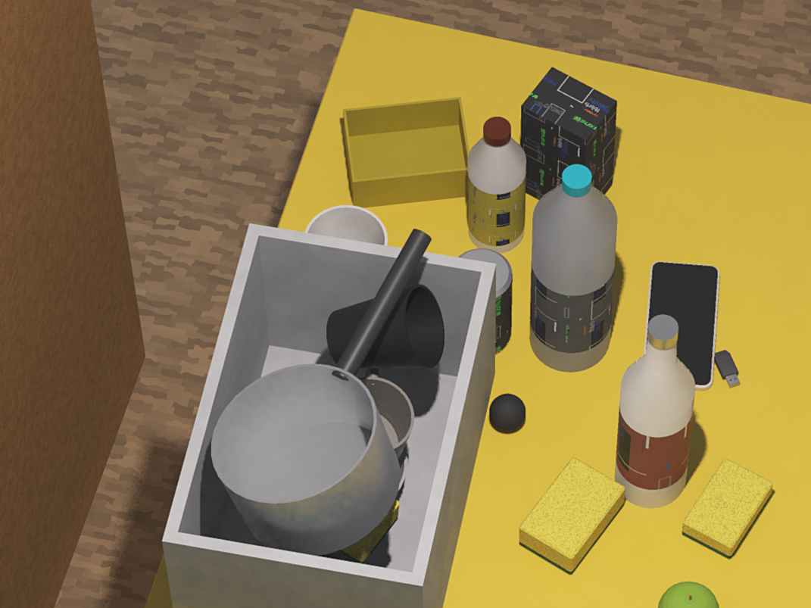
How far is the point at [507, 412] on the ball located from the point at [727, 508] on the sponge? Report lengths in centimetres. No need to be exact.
26 cm
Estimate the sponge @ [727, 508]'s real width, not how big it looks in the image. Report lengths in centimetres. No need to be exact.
6 cm
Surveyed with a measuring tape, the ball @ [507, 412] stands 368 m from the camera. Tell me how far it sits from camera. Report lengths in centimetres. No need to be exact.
I think there's been a mix-up: it looks like 368 cm, not 368 m.
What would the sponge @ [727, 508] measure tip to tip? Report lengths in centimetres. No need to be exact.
10 cm
